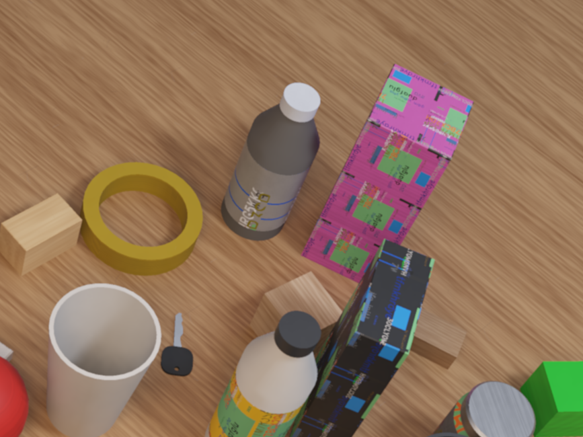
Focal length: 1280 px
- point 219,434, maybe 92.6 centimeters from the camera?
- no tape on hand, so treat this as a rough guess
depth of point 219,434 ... 96.1 centimeters.
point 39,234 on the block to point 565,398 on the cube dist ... 45.1 centimeters.
